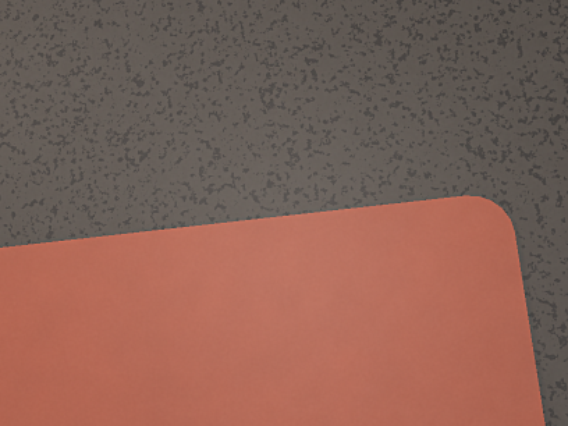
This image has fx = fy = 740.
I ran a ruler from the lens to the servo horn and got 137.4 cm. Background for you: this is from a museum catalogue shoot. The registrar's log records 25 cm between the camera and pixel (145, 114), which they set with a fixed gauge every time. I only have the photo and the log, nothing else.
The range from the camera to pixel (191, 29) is 25.6 cm.
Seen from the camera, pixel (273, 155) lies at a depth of 24.3 cm.
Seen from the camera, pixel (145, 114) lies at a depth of 25 cm.
